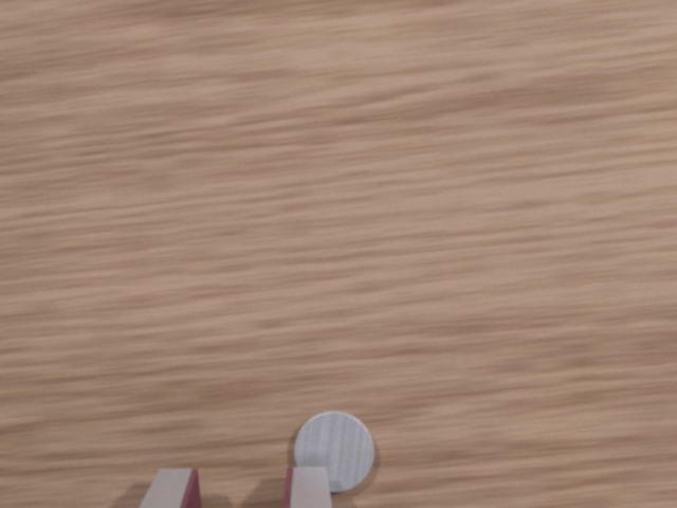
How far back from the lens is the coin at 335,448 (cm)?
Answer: Around 14 cm
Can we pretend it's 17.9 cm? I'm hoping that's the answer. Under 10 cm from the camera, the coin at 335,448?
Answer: Nope
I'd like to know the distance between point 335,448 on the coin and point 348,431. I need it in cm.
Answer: Around 0.5 cm
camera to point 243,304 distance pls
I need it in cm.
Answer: Around 14.3 cm
